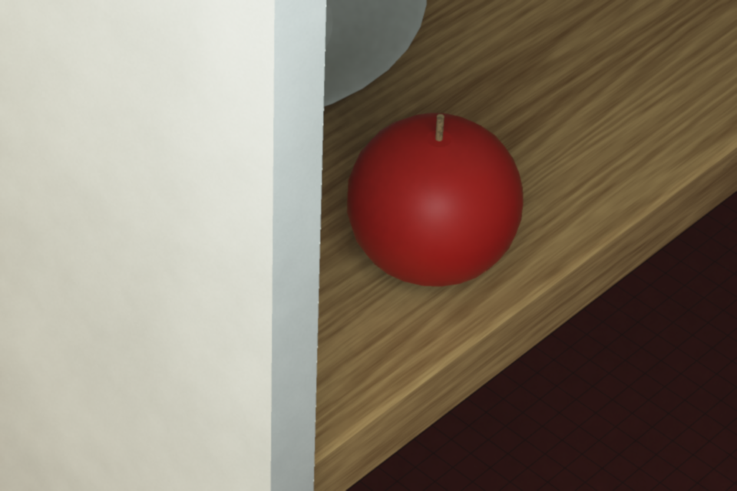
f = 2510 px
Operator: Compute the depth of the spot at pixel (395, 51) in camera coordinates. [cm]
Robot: 96.3 centimetres
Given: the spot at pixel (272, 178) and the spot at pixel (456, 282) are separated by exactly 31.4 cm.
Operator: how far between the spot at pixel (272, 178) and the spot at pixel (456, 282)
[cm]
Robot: 31.4 centimetres
